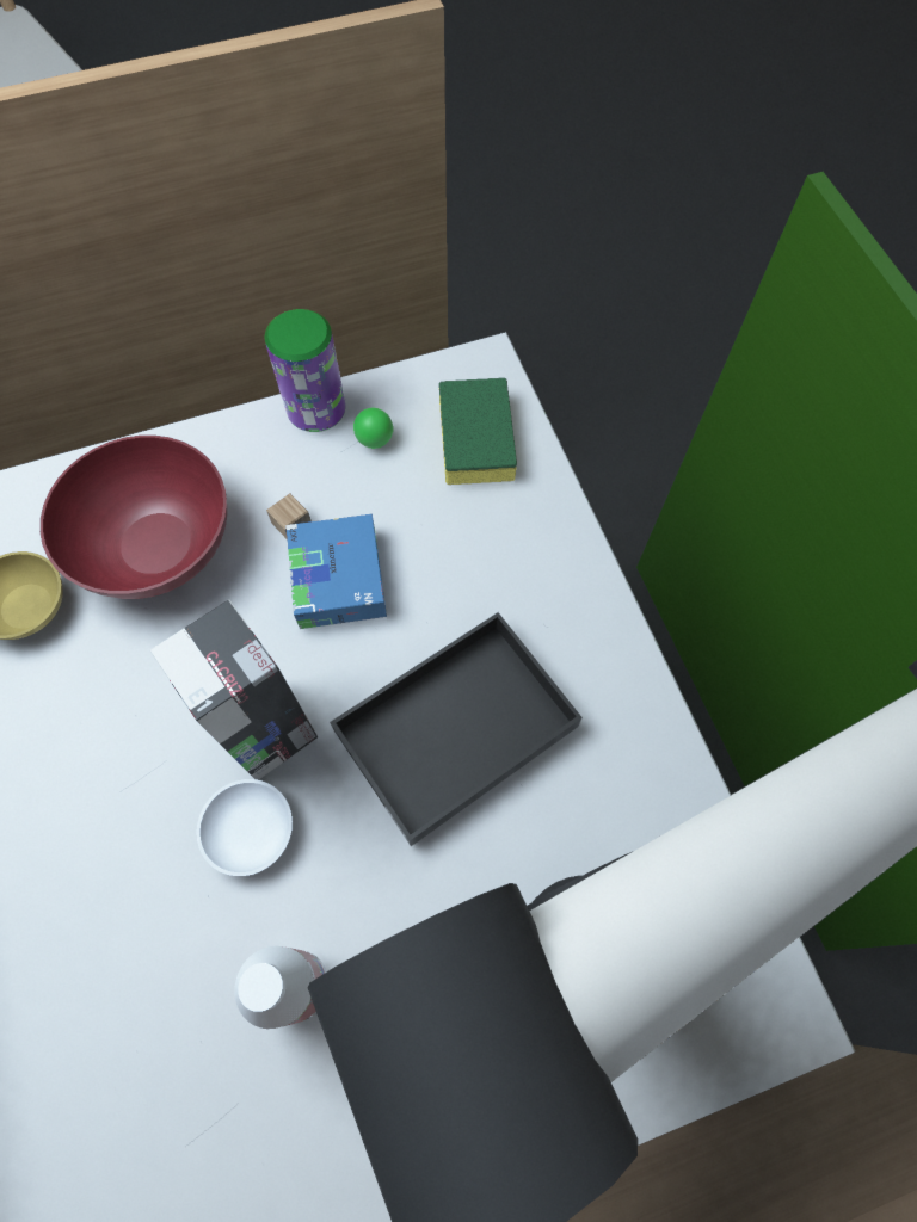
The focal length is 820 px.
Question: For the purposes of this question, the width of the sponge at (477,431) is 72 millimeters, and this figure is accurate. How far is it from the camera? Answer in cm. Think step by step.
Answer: Real size ≈ 7.2 cm, as given
Edge pixels: (442, 433), (512, 428)
Size in pixels = √((512 − 442)² + (433 − 428)²) = 70 px
Depth = focal length × real size / size in pixels = 820 × 7.2 / 70 = 84.3 cm
